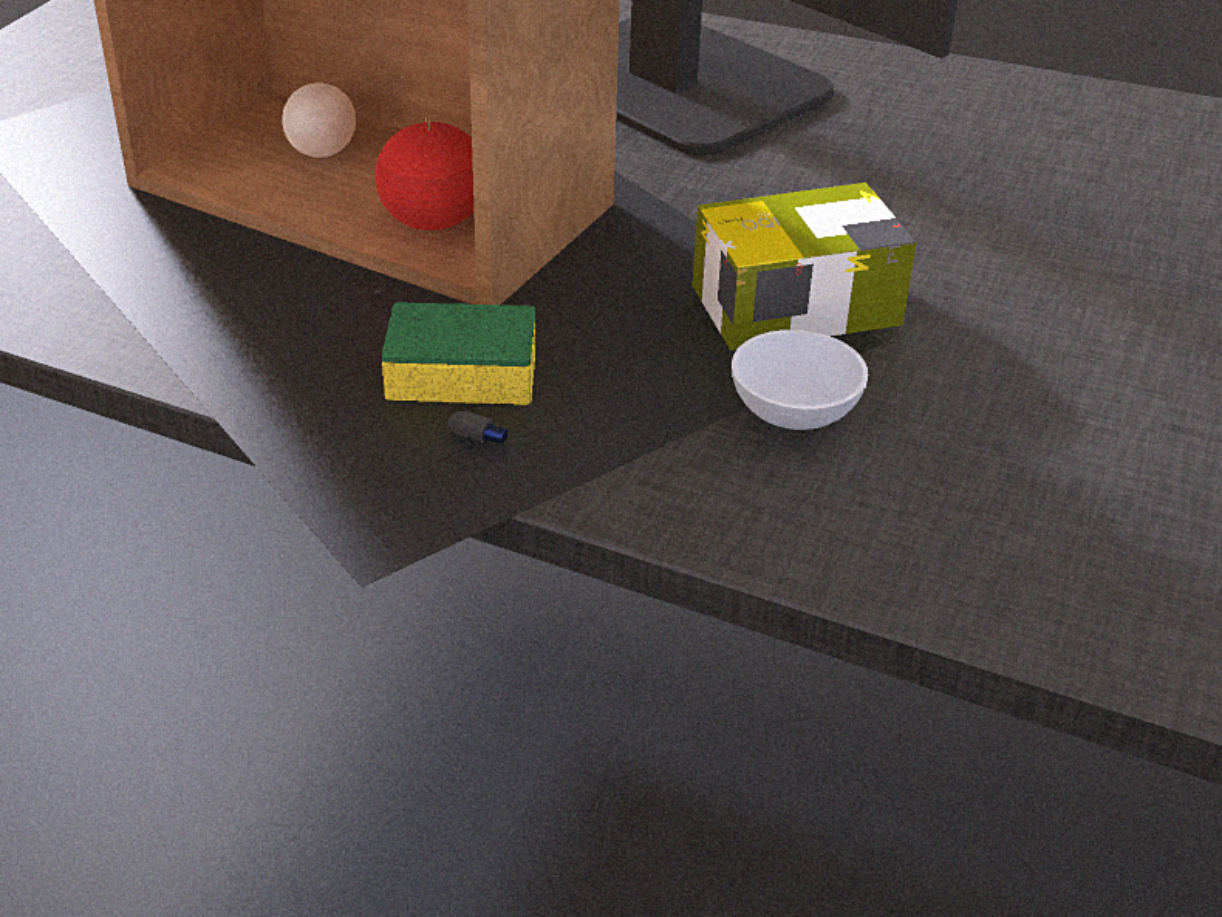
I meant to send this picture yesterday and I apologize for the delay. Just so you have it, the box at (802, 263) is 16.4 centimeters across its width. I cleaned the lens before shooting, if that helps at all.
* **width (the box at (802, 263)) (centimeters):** 16.4
